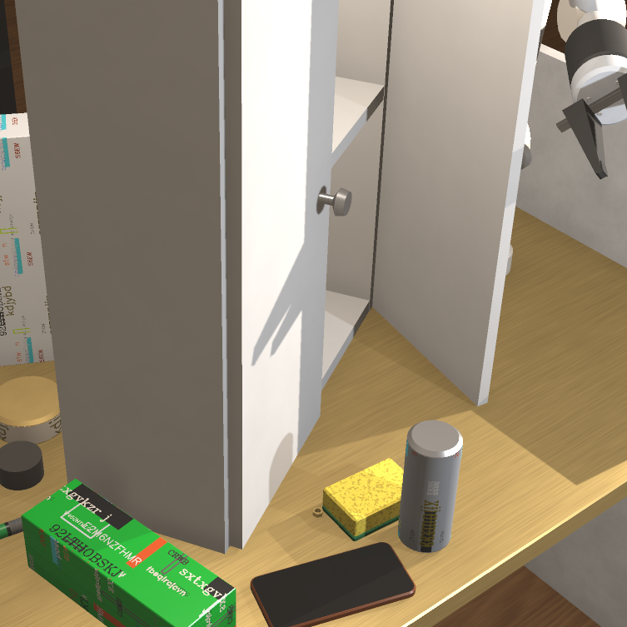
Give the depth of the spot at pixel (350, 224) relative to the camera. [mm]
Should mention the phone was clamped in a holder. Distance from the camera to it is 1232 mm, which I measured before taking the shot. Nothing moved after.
1232 mm
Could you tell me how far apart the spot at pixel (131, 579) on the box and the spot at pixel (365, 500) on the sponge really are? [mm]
214 mm
